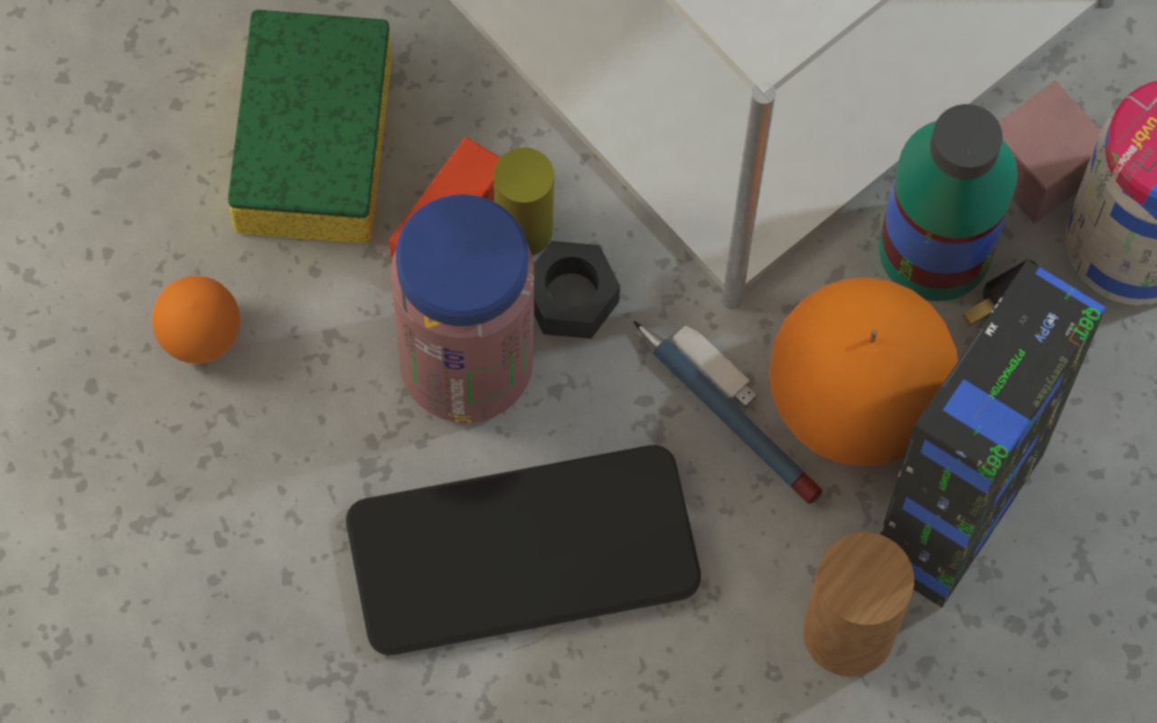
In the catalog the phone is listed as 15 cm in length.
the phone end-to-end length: 15 cm
